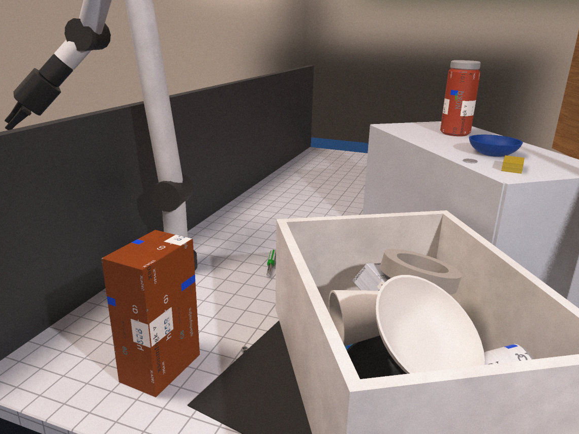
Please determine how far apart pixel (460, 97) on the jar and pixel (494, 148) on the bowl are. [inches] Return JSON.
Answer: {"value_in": 7.5}
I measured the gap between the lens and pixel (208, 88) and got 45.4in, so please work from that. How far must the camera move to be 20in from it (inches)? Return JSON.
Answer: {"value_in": 25.4}
